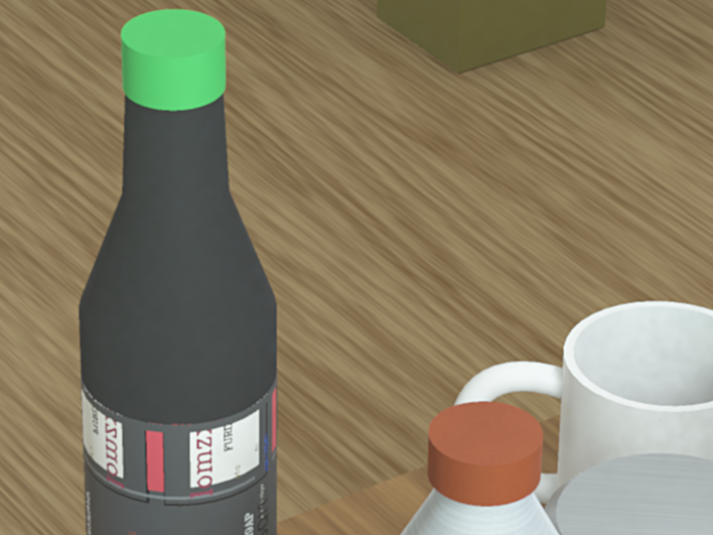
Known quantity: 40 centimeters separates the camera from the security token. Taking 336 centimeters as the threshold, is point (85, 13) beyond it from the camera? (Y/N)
N.
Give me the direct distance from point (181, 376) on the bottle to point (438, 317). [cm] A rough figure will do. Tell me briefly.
Around 142 centimeters, point to point.
